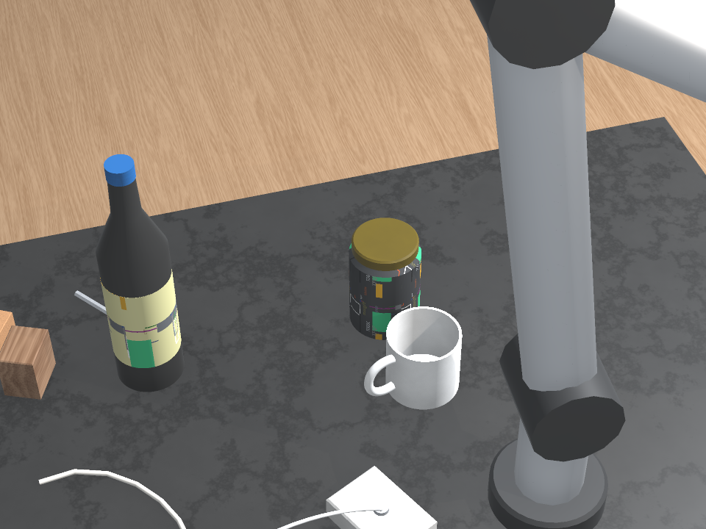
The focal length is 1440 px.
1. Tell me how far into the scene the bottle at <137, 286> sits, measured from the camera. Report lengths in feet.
4.9 feet.
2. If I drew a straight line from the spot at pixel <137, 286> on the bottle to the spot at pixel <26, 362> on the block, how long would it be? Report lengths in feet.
0.6 feet.
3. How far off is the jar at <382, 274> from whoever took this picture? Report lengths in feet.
5.2 feet.
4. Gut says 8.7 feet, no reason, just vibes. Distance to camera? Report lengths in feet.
5.2 feet.
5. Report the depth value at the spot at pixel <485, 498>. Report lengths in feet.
4.9 feet.
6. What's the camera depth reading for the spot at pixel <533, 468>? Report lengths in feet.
4.7 feet.
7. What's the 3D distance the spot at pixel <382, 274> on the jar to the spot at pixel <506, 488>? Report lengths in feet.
0.9 feet.
